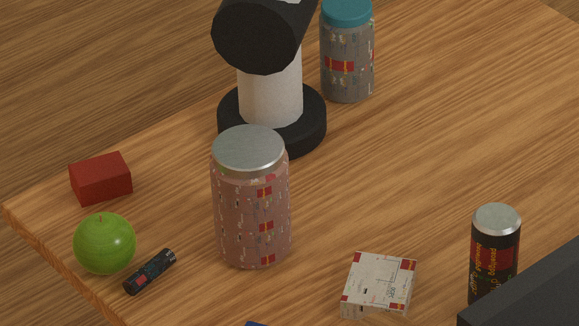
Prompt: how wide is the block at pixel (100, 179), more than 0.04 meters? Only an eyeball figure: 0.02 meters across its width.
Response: Yes.

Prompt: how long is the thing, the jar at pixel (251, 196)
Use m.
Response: 0.17 meters.

